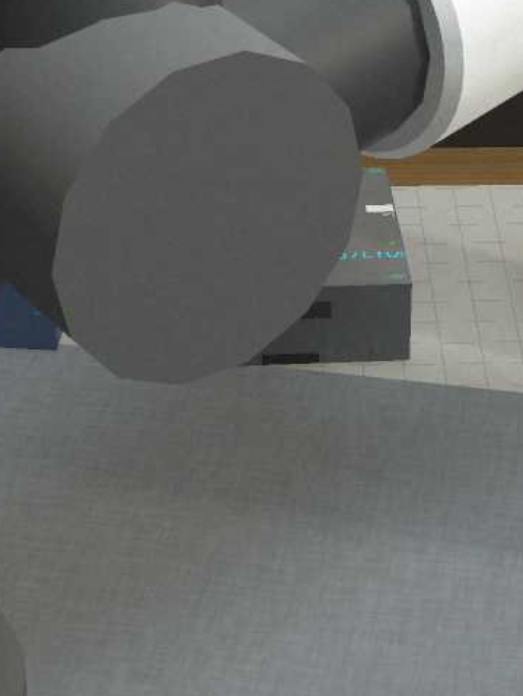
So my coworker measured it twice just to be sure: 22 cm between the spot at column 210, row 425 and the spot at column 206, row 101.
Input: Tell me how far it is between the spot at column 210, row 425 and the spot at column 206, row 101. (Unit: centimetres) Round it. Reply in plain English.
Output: The 3D distance between the spot at column 210, row 425 and the spot at column 206, row 101 comes to 22 cm.
